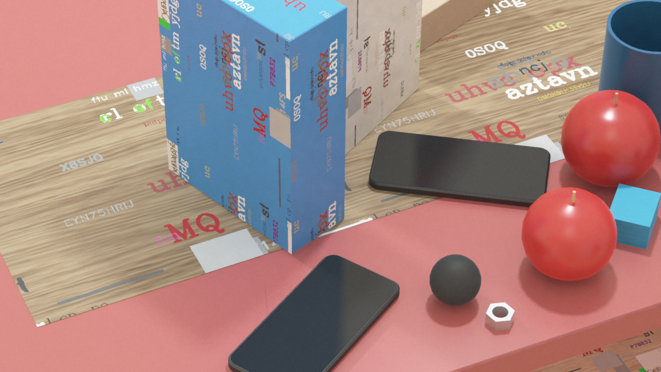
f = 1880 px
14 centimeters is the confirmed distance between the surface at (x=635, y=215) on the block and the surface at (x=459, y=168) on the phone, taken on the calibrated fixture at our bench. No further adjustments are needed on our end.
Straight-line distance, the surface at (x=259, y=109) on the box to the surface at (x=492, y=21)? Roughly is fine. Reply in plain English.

It comes to 34 centimeters.

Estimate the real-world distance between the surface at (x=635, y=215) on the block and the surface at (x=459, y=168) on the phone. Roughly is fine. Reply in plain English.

The stated value is 14 centimeters.

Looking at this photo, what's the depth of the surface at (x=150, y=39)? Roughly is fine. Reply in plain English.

The camera is 154 centimeters from the surface at (x=150, y=39).

